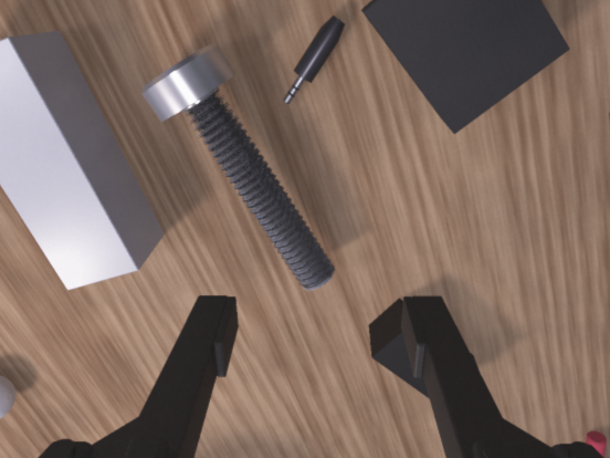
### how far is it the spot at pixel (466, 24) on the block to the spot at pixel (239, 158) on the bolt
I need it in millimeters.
105

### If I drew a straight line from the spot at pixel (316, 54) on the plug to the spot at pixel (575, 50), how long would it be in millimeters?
112

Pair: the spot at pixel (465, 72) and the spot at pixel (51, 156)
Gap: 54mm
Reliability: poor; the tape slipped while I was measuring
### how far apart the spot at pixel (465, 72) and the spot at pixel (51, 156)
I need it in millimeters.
172

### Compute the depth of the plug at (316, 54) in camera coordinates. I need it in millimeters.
203

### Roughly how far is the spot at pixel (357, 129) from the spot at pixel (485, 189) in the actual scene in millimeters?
71

